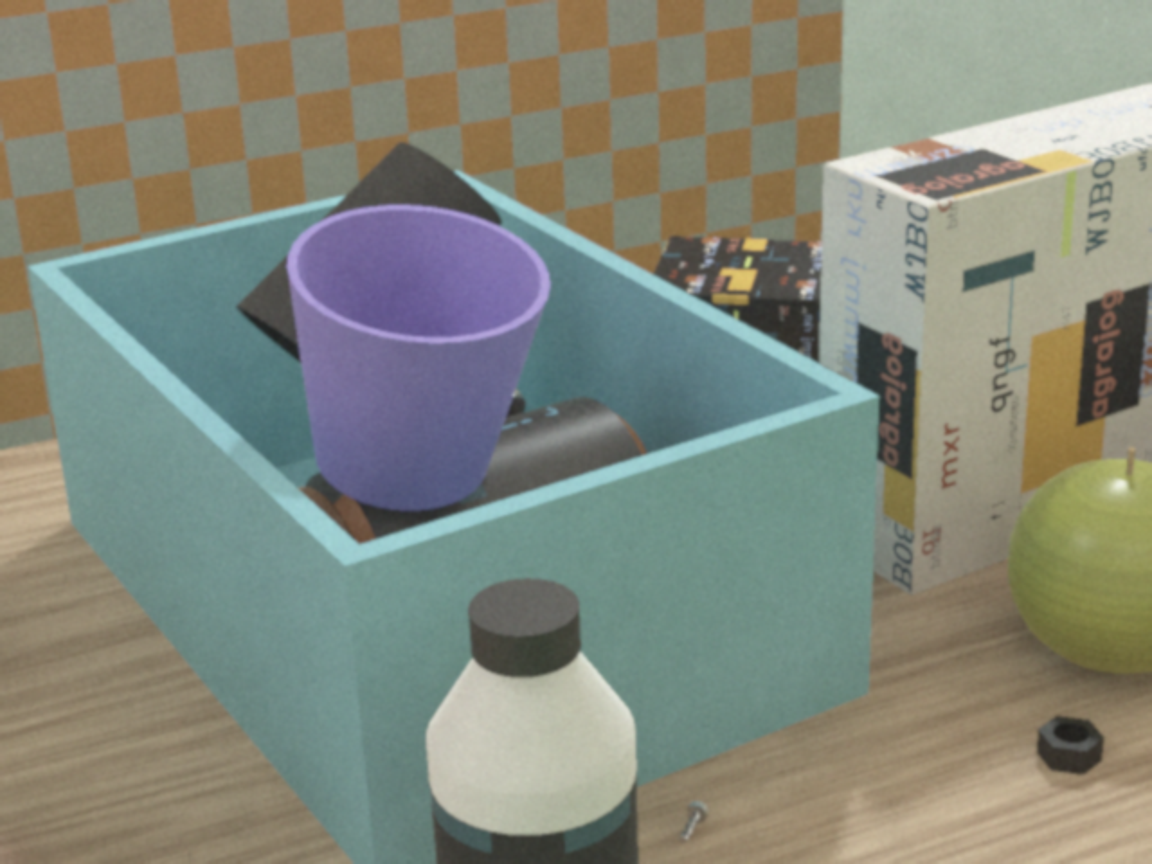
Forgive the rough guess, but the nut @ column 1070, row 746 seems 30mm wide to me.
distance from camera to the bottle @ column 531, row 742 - 527mm
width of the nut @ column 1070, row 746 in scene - 22mm
